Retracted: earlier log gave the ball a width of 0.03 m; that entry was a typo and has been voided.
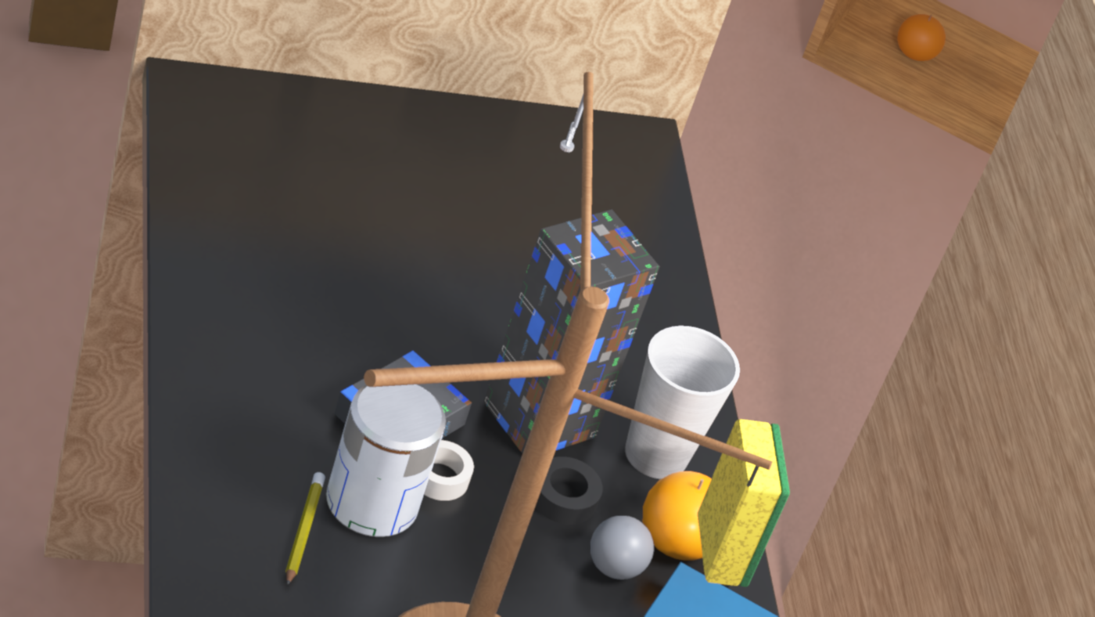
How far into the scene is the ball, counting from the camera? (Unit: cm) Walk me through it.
True size ≈ 4.9 cm
Endpoints: (590, 547), (653, 547)
Size in pixels = 653 - 590 = 63 px
Focal length ≈ 2750 px
Depth = focal length * true size / size in pixels = 2750 * 4.9 / 63 = 213.9 cm
